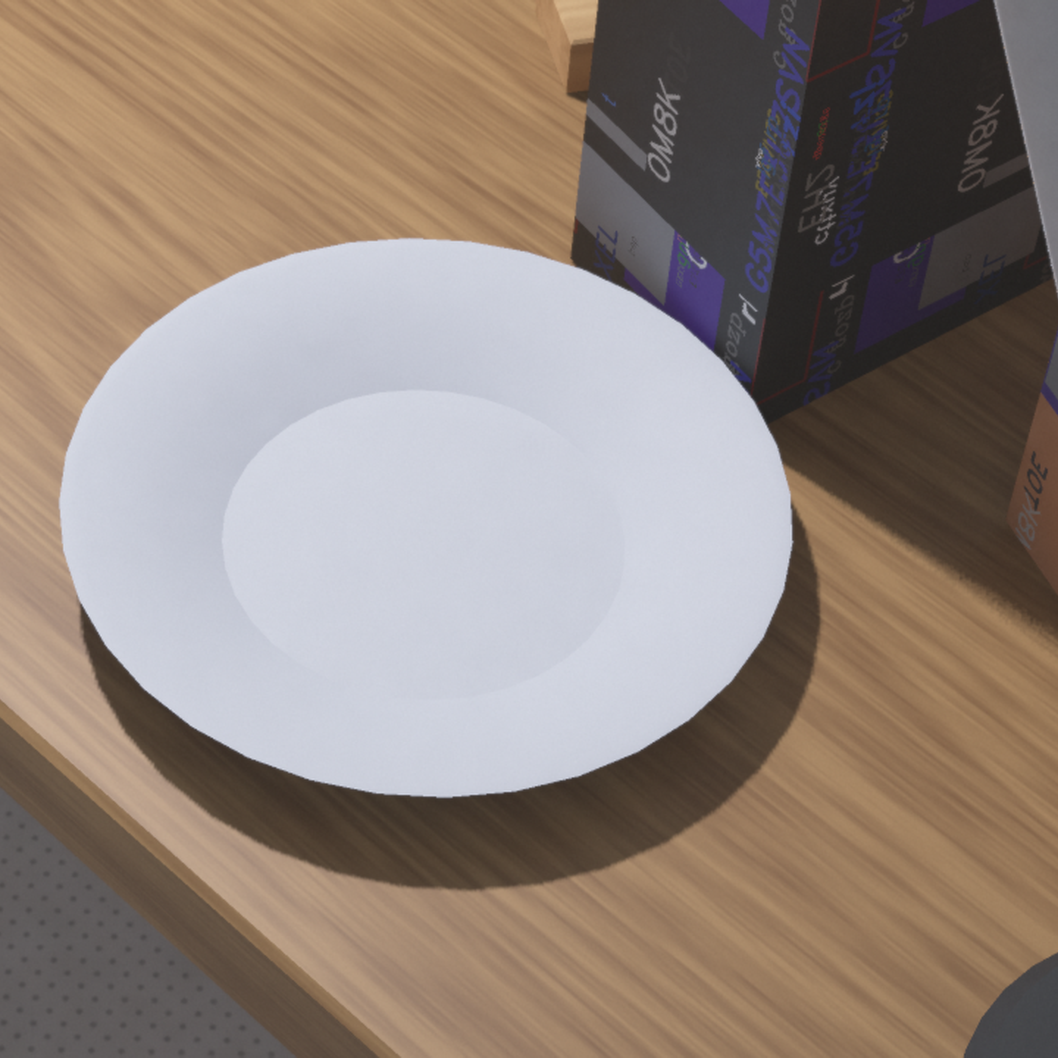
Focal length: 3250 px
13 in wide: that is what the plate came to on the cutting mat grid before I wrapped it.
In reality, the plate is 13 in wide.
